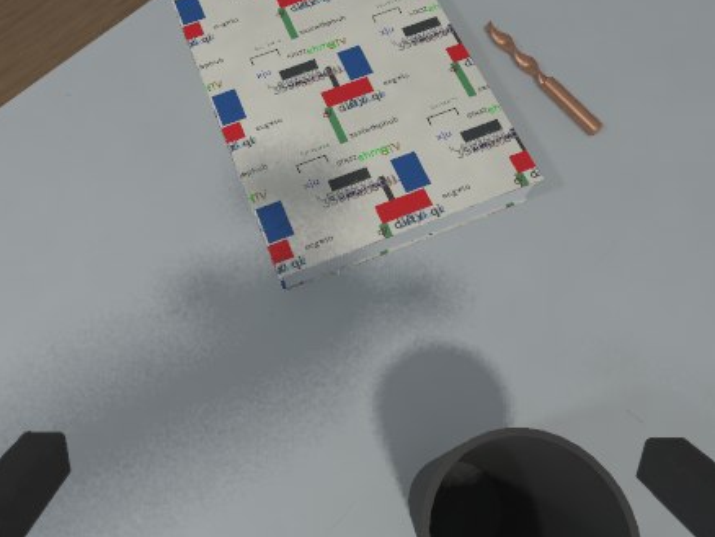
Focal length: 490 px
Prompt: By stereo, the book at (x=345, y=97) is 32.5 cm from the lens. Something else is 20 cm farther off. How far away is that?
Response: 52.5 cm.

